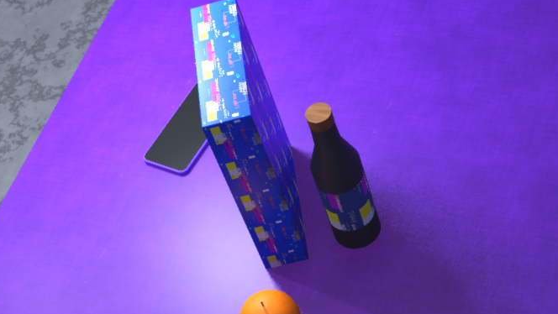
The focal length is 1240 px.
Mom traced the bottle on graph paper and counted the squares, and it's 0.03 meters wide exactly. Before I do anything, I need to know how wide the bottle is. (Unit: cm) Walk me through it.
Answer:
Actual size = 3.0 cm (your figure)
Answer: 3.0 cm
